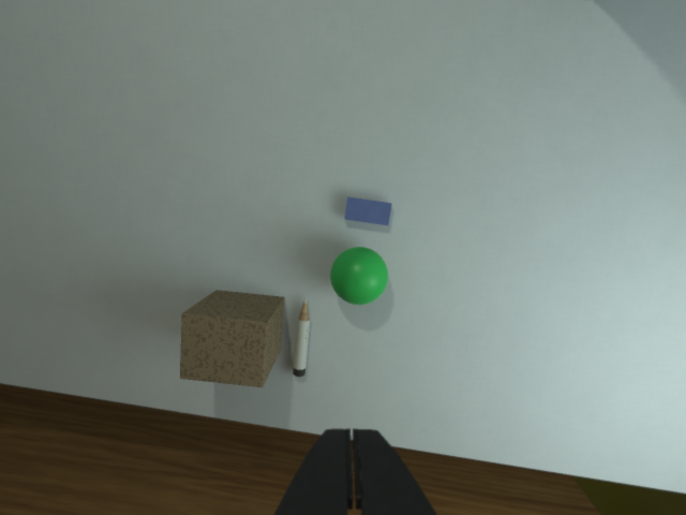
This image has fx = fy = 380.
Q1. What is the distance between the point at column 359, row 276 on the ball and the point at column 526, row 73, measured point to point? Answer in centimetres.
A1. Straight line: 29.7 cm.

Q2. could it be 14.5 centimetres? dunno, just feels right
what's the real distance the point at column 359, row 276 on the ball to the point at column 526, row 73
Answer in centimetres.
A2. Just about 29.7 cm.

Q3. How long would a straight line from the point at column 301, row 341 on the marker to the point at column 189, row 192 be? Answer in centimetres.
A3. Roughly 22.8 cm.

